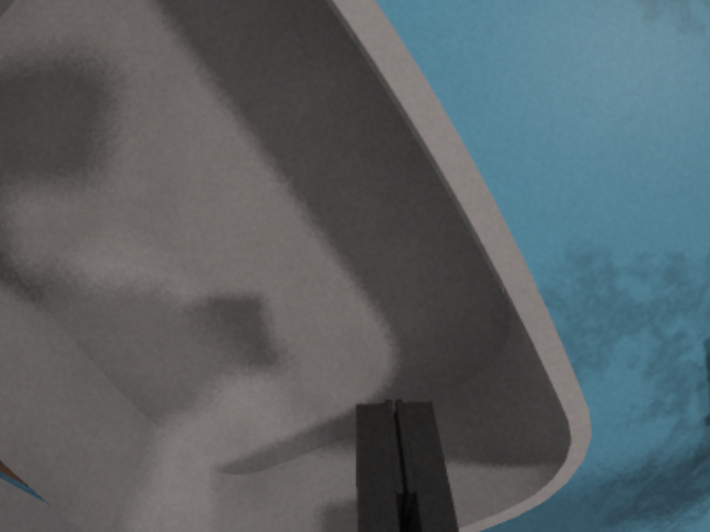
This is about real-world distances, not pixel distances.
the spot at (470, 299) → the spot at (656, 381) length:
10.2 cm.
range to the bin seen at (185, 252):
14.4 cm.
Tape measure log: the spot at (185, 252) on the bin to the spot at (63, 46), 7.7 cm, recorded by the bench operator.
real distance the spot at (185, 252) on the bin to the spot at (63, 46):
7.7 cm.
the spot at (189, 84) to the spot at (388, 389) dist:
12 cm.
